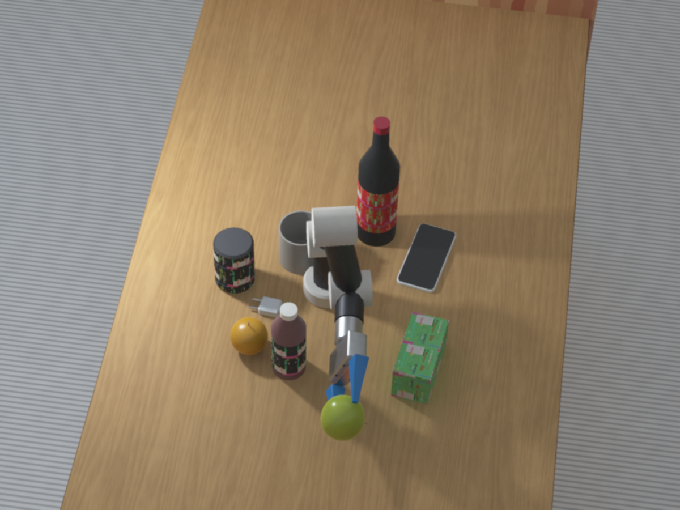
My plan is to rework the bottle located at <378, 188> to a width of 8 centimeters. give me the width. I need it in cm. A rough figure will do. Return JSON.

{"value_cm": 7}

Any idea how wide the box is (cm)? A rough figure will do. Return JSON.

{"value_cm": 7}

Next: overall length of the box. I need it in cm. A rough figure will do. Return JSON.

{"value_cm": 15}

